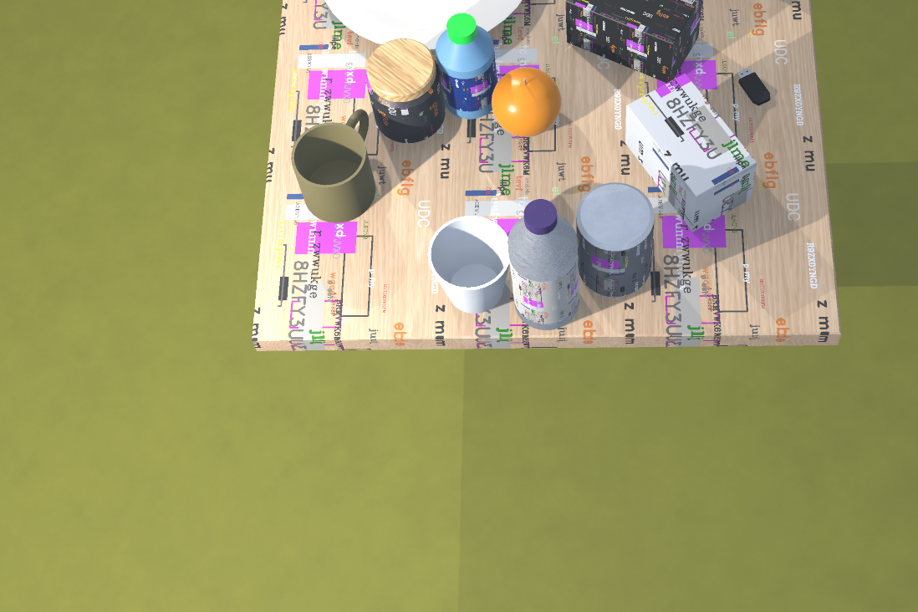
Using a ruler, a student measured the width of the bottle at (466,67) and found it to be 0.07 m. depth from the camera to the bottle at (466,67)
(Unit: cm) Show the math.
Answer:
True span = 7.0 cm (given)
Opposite edges: (439, 69), (495, 62)
Apparent span = √((495 − 439)² + (69 − 62)²) = 56 px
Focal length ≈ 1560 px
Distance = focal length × true span ÷ apparent span = 1560 × 7.0 ÷ 56 = 195.0 cm
